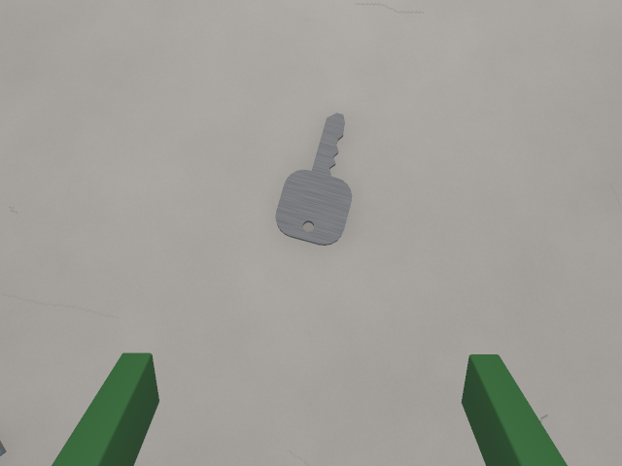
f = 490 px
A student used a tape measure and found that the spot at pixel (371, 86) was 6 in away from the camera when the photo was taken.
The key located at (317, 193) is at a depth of 6 in.
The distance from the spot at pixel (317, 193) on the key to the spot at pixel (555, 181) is 3 in.
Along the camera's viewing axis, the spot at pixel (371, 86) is 6 in out.
